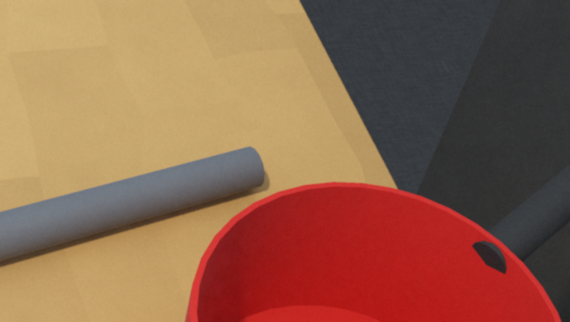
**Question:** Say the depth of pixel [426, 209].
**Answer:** 534 millimetres

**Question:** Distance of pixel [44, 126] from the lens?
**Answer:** 647 millimetres

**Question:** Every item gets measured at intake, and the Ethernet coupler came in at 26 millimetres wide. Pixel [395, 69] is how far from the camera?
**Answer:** 2060 millimetres

